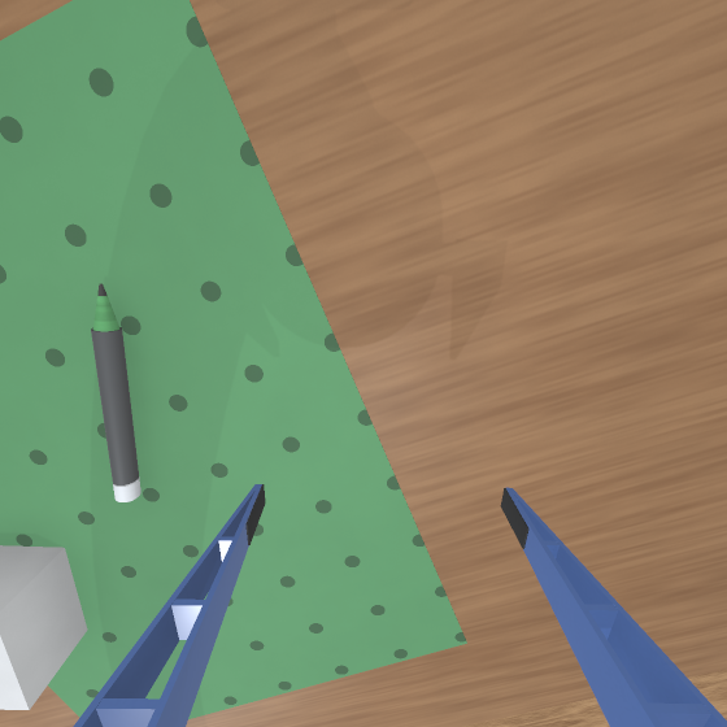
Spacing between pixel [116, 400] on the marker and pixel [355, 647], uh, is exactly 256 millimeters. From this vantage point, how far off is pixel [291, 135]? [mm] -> 168
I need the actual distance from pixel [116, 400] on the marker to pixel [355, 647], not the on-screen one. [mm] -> 256
